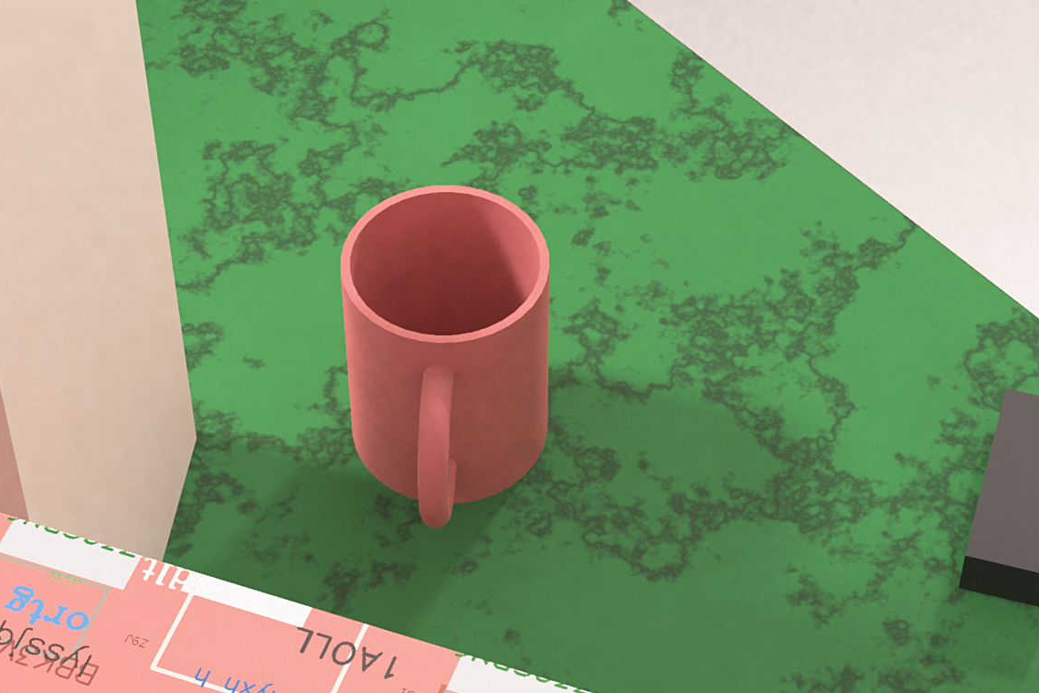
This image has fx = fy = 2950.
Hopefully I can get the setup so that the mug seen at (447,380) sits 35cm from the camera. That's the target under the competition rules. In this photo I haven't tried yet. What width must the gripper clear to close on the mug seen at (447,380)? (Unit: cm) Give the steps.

Distance ≈ 98.9 cm
Edges: (347, 357), (547, 357)
Size in the image = 547 − 347 = 200 px
Actual size = distance × size in the image ÷ focal length = 98.9 × 200 ÷ 2950 = 6.7 cm
